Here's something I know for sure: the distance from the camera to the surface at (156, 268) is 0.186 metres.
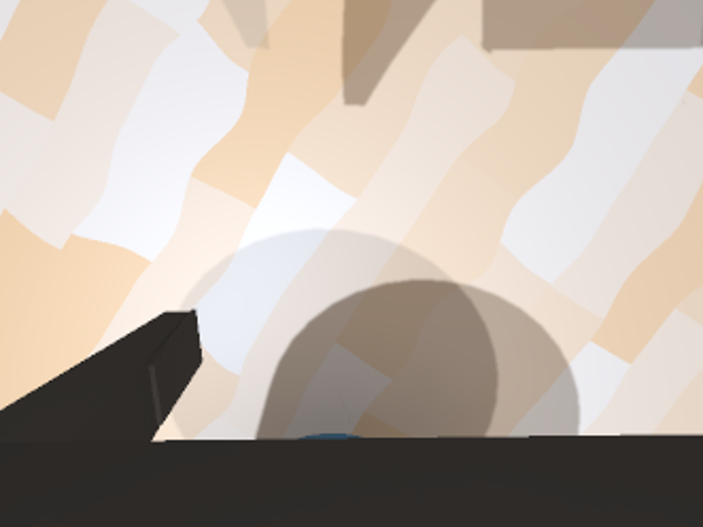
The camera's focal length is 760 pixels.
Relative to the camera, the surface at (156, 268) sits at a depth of 0.186 metres.
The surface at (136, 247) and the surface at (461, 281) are 0.075 metres apart.
